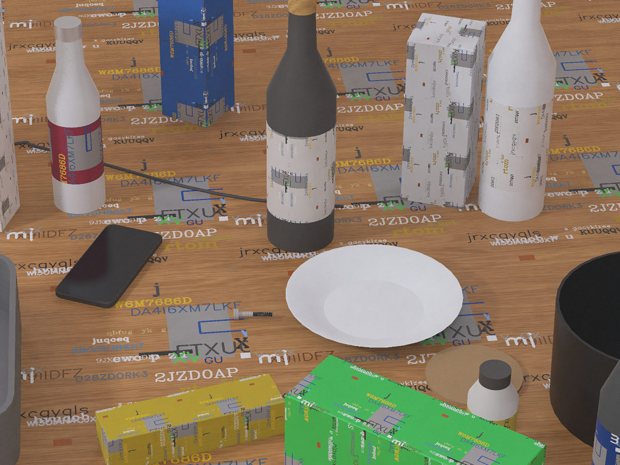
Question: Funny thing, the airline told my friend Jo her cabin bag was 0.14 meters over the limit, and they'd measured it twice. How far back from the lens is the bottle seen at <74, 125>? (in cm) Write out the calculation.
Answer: Actual span ≈ 6.0 cm
Endpoints: (47, 116), (100, 113)
Span in pixels = √((100 - 47)² + (116 - 113)²) = 53 px
Focal length ≈ 1860 px
Depth = focal length × actual span / span in pixels = 1860 × 6.0 / 53 = 210.6 cm
